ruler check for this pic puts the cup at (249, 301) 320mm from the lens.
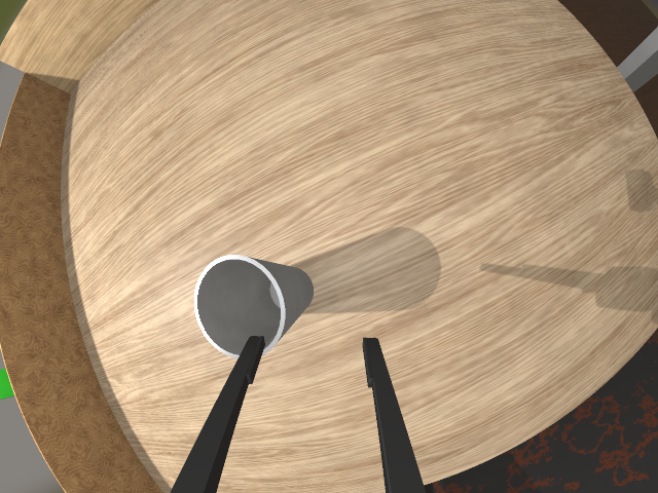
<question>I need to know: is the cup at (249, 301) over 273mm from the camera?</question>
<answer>Yes</answer>
